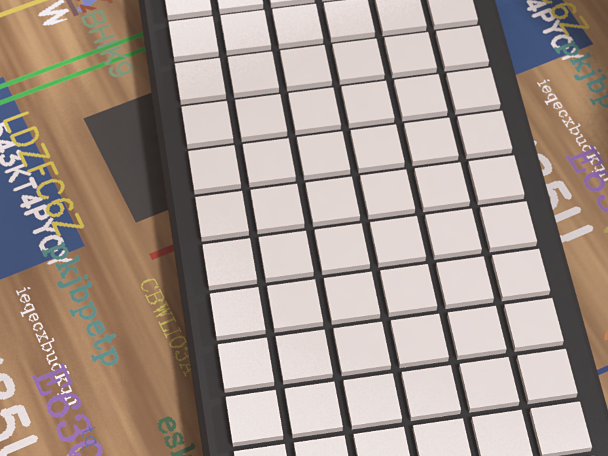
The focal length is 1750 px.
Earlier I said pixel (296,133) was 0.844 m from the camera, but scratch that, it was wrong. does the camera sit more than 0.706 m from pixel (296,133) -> no
